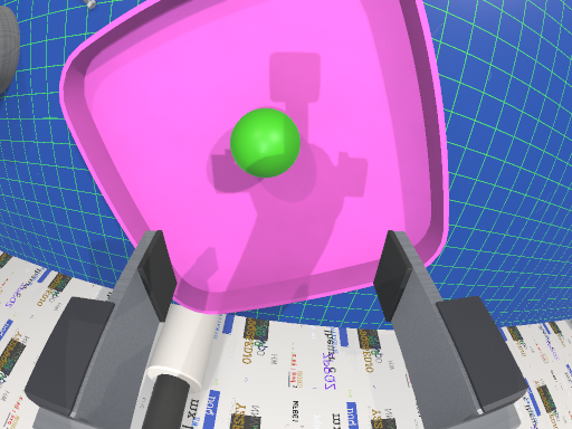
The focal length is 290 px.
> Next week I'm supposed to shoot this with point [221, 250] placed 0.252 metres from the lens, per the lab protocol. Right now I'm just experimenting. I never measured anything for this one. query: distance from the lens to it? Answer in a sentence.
I'd say 0.243 metres.
